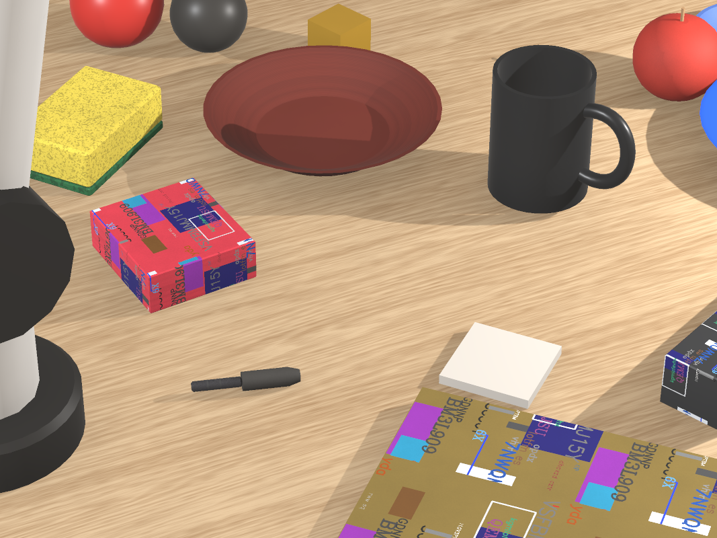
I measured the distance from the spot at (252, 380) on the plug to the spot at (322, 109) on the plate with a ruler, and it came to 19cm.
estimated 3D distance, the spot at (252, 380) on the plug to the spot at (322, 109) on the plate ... 19cm
